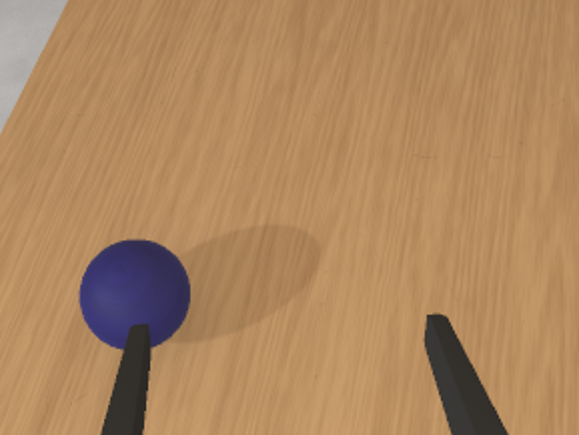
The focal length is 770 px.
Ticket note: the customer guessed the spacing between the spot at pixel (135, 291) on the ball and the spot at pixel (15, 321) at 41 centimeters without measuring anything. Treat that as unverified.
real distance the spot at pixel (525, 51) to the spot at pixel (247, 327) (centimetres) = 18
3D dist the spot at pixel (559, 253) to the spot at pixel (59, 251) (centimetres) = 20
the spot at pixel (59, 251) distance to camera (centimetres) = 33
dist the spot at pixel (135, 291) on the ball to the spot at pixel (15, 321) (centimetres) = 7
